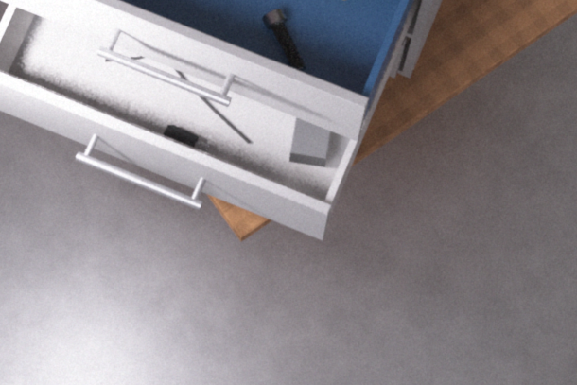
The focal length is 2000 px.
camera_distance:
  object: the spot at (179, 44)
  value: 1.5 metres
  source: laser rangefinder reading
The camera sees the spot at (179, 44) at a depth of 1.5 metres.
